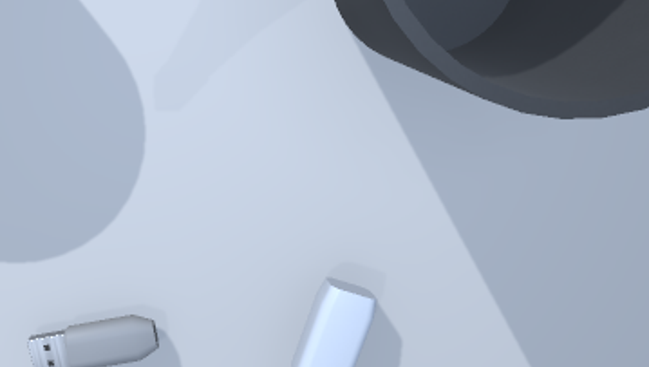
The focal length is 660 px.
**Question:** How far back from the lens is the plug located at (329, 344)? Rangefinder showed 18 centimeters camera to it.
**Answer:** 18 centimeters

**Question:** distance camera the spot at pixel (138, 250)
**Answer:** Approx. 18 centimeters

